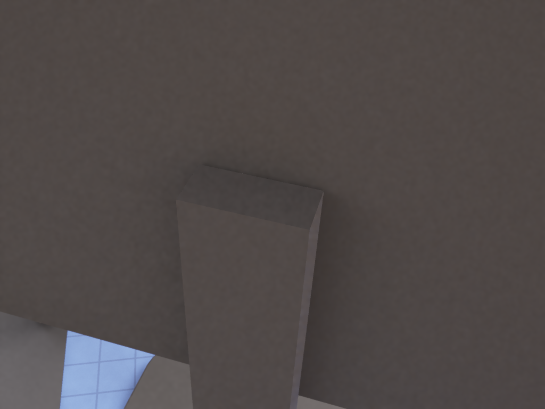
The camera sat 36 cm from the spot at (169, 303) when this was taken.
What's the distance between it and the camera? That's 36 cm.
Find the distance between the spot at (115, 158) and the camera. It's 29.8 cm away.
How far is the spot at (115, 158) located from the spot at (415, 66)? Straight line: 15.3 cm.
